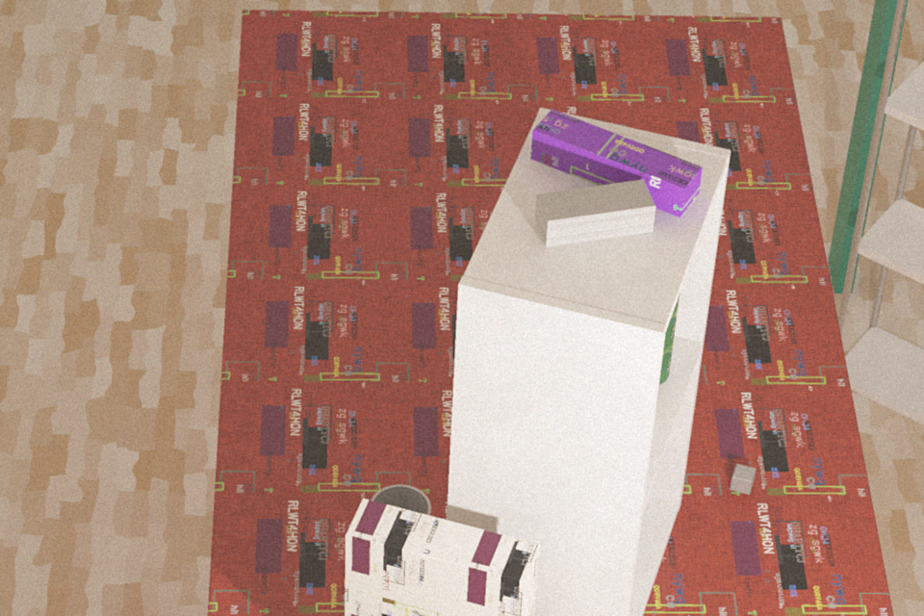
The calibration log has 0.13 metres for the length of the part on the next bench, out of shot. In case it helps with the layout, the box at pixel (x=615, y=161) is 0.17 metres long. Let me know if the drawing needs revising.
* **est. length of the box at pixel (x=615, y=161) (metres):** 0.17
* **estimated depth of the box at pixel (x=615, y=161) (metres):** 2.47
